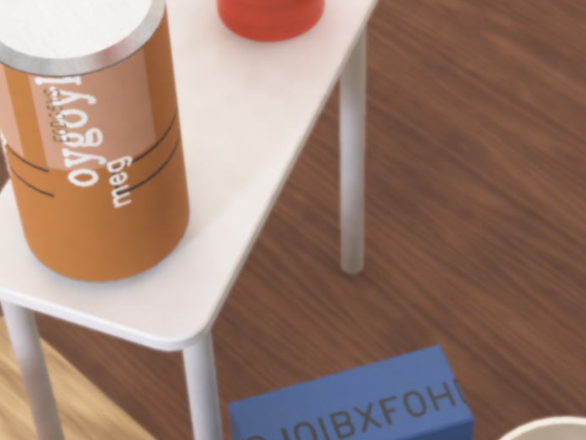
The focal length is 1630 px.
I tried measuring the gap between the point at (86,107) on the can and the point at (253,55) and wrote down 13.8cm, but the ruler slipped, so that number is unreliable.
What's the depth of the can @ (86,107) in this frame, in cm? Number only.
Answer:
54.4
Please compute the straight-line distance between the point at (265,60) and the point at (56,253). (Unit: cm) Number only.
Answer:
14.1
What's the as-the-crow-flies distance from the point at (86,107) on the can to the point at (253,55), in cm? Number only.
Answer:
16.7
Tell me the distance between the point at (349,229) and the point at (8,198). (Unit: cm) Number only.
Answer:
24.3
